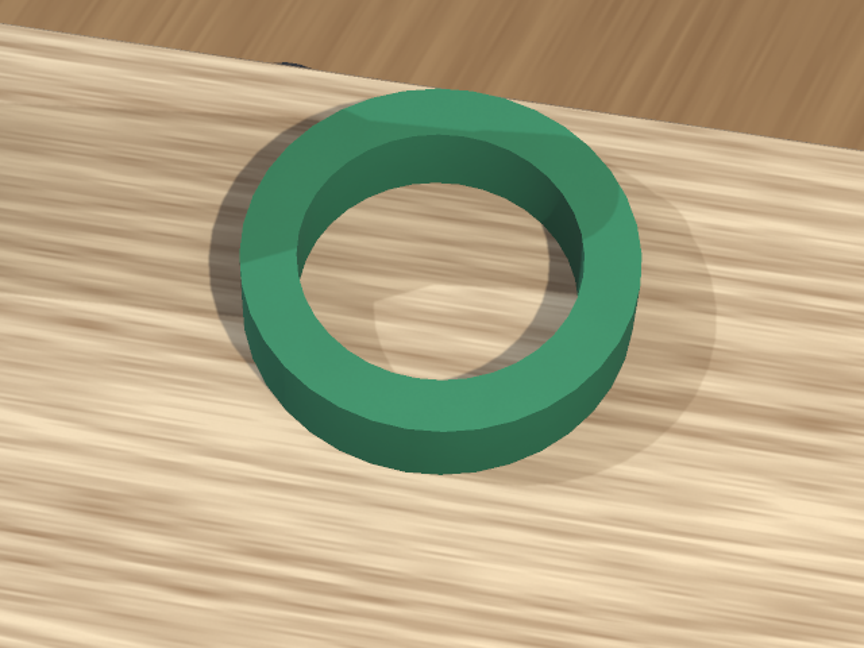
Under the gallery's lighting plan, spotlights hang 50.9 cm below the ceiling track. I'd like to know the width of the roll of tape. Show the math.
Distance ≈ 76.3 cm
Opposite edges: (240, 282), (640, 282)
Size in pixels = 640 - 240 = 400 px
Focal length ≈ 2910 px
Actual size = distance * size in pixels / focal length = 76.3 * 400 / 2910 = 10.5 cm
